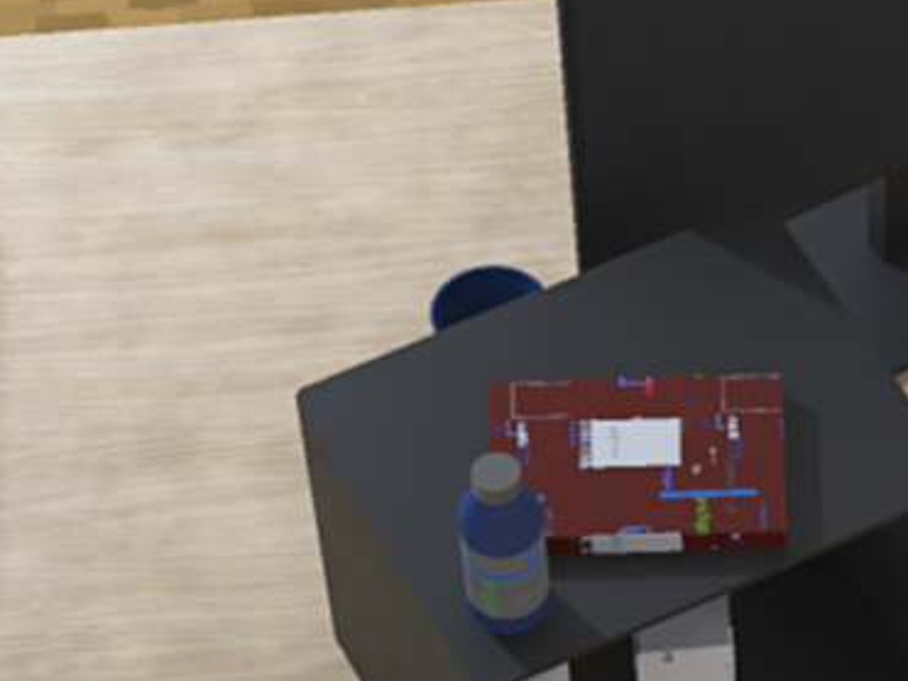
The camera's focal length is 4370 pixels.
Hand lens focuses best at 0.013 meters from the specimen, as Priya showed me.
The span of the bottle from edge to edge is 0.05 meters.
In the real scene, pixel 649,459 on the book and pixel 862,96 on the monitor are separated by 0.41 meters, point to point.
